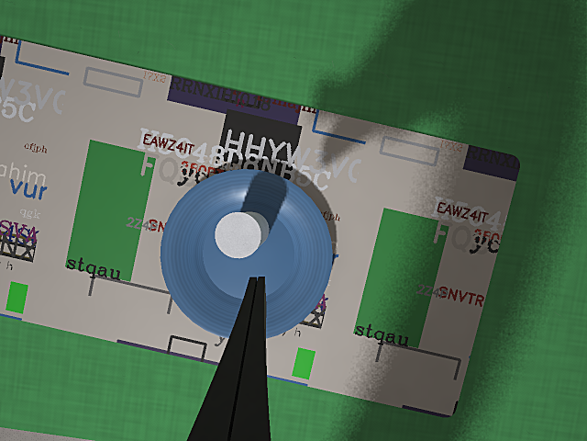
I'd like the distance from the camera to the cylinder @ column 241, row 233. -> Its depth is about 17 cm.
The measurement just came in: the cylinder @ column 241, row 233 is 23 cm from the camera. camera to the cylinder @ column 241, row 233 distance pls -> The stated value is 23 cm.
